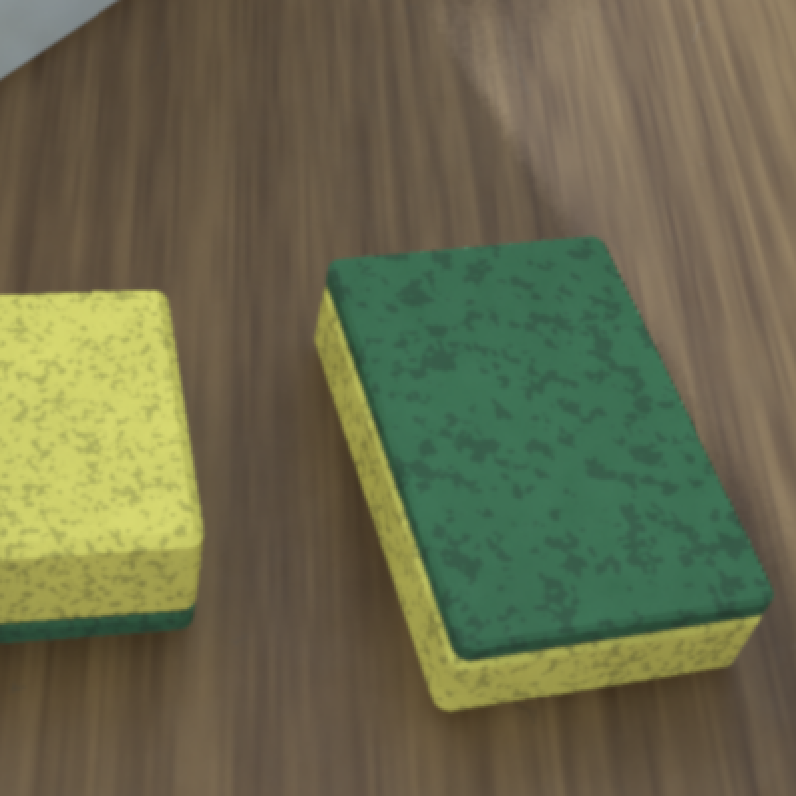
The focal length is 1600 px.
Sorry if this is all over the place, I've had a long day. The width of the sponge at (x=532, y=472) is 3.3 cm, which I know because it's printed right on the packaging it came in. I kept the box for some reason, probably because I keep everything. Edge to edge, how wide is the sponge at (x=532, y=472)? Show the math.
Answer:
Physical size = 3.3 cm (your figure)
So the width is 3.3 cm.
